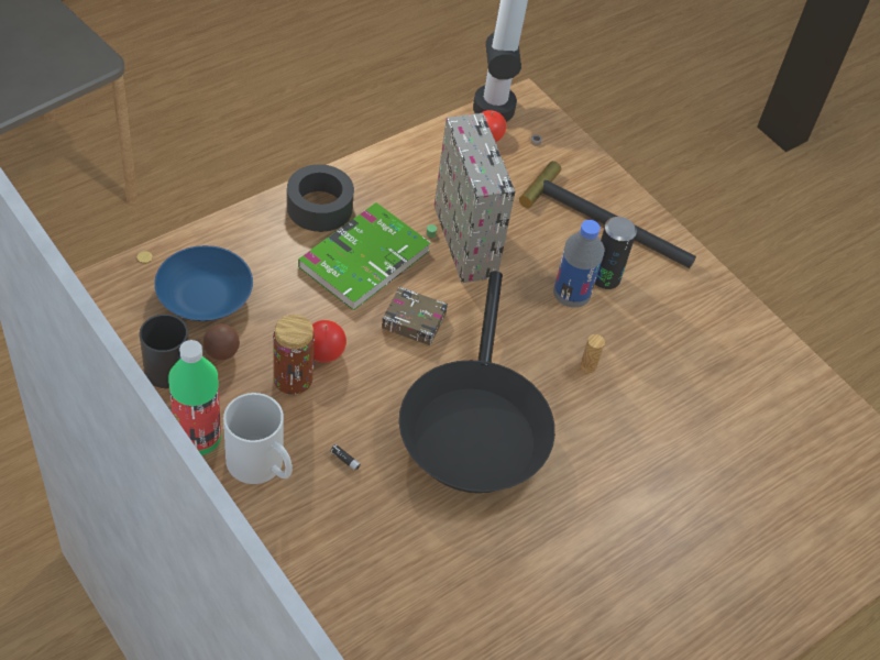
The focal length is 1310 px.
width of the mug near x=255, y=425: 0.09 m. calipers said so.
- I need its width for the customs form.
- 0.09 m
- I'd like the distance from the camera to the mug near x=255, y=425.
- 2.11 m
